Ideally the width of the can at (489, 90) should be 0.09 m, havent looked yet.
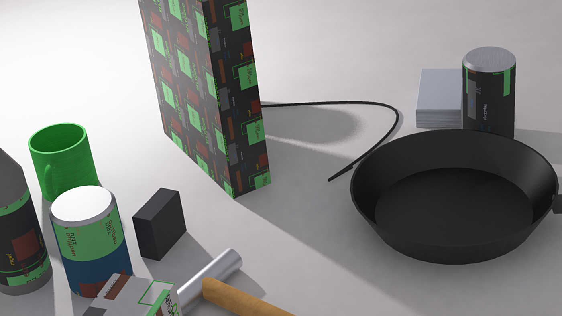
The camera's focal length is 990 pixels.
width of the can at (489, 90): 0.07 m.
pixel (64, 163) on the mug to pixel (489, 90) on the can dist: 0.54 m.
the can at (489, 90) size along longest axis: 0.11 m.
